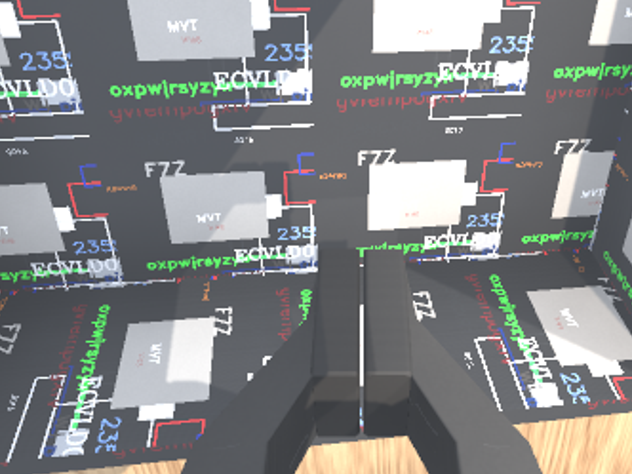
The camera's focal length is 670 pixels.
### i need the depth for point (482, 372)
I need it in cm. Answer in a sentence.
It's 20 cm away.

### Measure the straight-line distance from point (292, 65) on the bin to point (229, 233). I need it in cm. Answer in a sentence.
My estimate is 6.3 cm.

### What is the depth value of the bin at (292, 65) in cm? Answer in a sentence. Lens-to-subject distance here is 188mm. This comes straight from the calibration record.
The depth is 18.8 cm.

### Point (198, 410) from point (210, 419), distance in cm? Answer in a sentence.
It comes to 0.5 cm.

